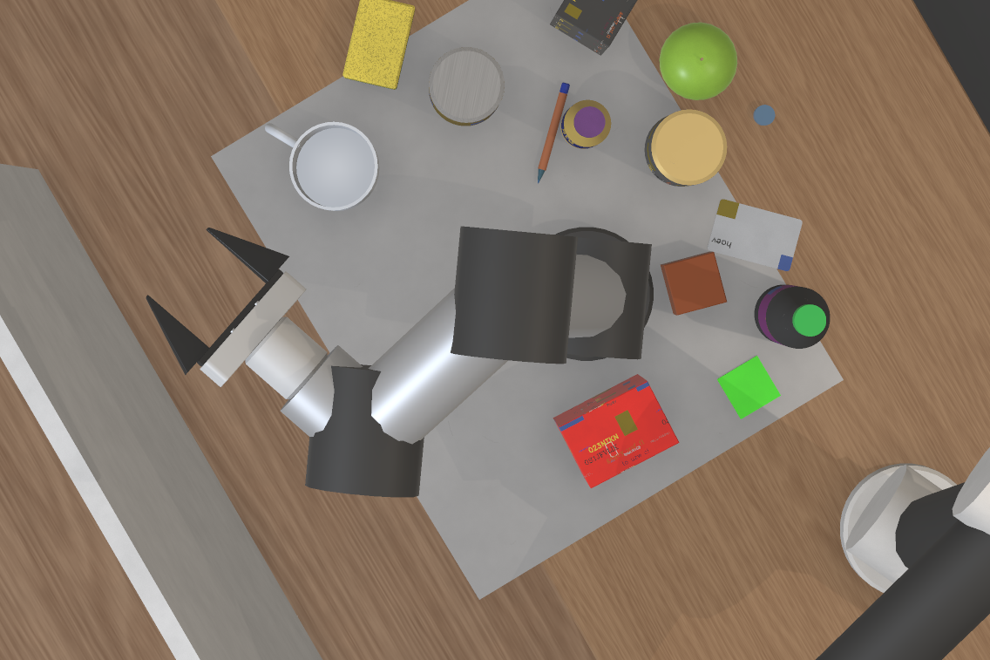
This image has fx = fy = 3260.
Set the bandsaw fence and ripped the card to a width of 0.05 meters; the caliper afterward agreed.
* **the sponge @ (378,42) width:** 0.05 meters
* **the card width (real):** 0.05 meters
